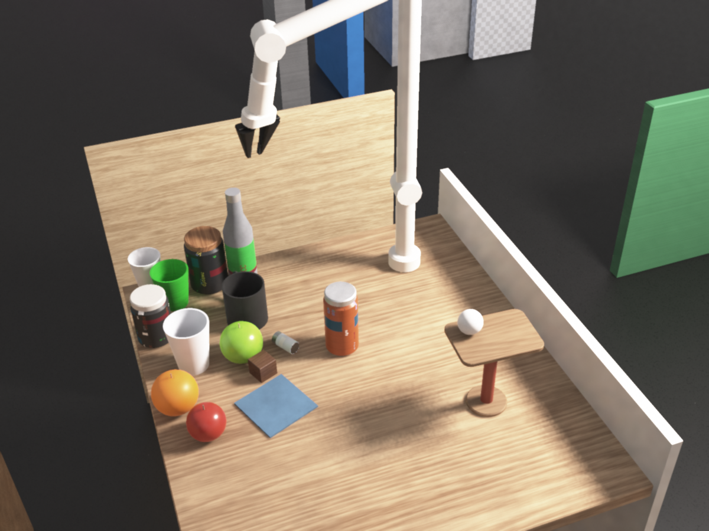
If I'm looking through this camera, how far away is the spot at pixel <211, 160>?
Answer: 210 centimetres
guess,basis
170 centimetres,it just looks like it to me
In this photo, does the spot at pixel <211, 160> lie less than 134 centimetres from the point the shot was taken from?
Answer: nope
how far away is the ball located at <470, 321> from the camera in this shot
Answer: 141 centimetres
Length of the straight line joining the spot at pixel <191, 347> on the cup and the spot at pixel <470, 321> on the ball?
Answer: 51 centimetres
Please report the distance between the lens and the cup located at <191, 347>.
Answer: 155 centimetres
